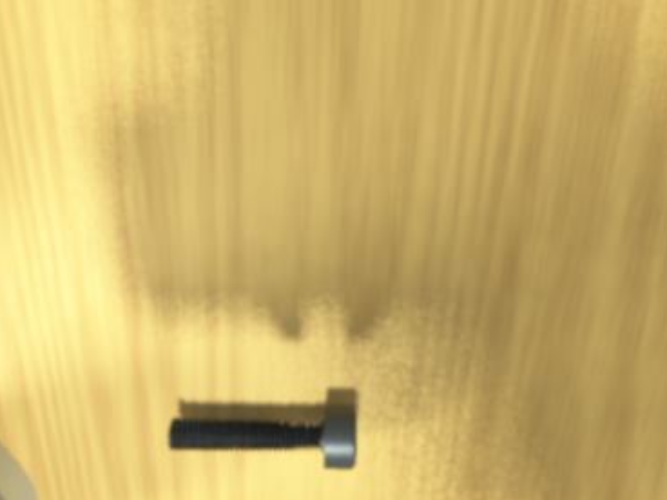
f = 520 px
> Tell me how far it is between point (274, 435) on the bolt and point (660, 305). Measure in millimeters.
147 mm.
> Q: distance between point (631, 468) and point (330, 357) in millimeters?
131 mm.
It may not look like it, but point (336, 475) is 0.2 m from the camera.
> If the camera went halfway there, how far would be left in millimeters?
100 mm.
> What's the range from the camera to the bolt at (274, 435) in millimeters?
179 mm.
